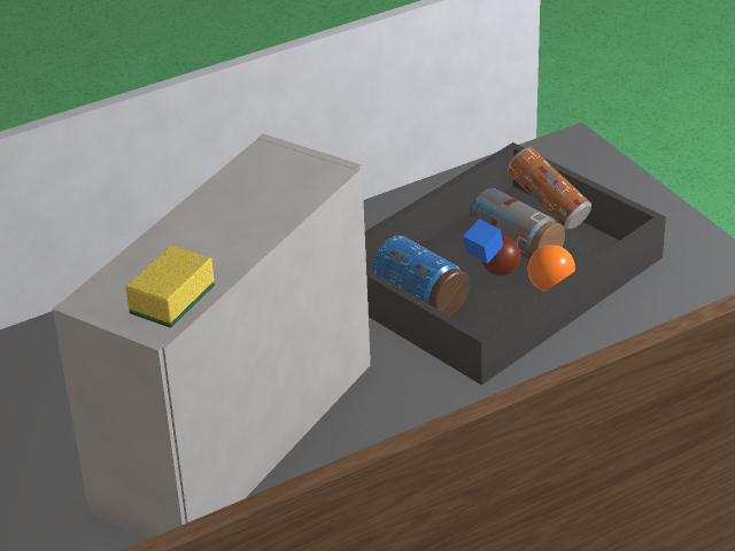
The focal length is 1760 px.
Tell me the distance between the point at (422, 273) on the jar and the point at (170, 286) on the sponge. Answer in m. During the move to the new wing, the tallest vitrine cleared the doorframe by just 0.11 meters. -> 0.58
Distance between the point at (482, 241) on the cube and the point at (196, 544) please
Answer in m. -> 1.18
